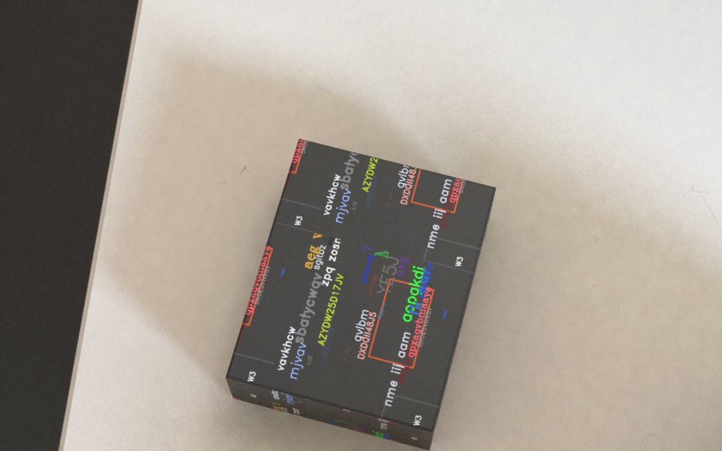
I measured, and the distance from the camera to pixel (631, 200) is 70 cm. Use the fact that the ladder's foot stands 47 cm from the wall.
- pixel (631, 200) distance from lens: 70 cm
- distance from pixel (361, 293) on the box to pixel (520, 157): 11 cm
